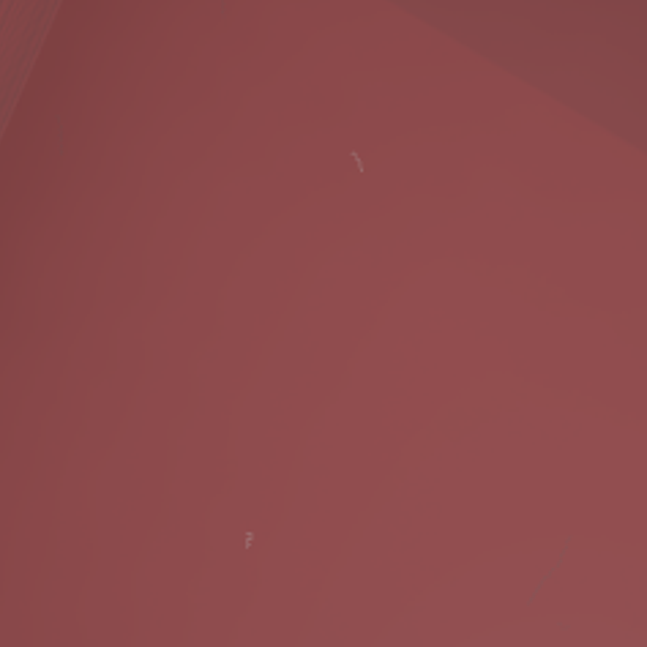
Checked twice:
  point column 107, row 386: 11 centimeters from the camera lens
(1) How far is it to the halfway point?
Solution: 5.5 centimeters
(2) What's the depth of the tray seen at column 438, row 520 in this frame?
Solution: Around 10.6 centimeters
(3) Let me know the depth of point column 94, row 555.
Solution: Around 11.1 centimeters
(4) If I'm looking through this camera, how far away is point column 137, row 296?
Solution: Around 10.9 centimeters
